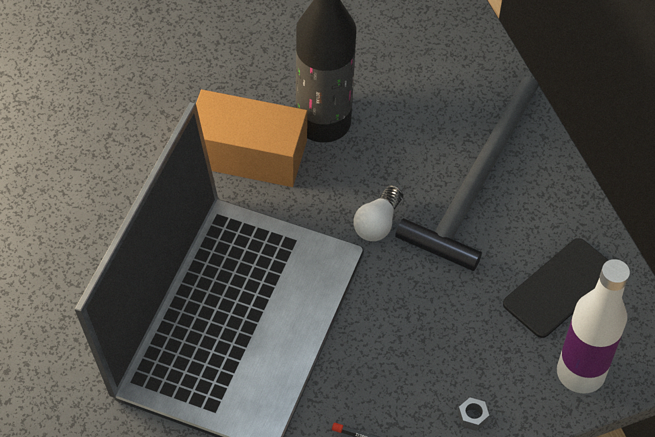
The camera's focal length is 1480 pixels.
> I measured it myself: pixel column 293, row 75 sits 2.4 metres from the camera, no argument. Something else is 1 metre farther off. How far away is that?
That comes to 3.4 metres.
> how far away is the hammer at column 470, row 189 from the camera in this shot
2.24 metres from the camera.
